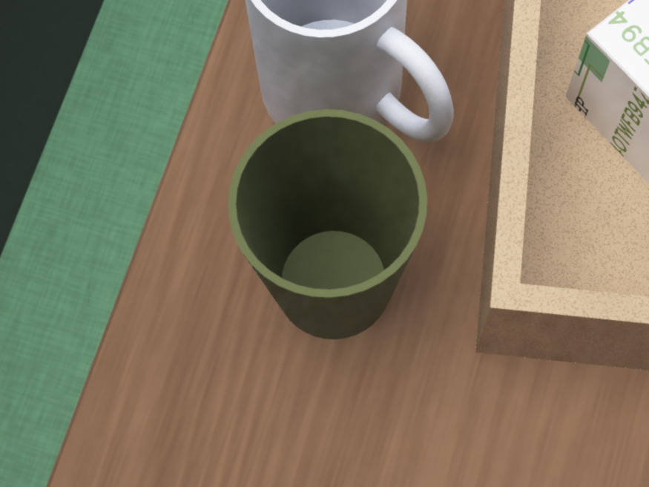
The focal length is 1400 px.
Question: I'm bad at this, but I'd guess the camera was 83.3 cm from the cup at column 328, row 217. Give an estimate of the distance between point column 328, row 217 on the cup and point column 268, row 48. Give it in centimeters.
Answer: 8.6

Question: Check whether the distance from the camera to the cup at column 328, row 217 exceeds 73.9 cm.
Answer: no

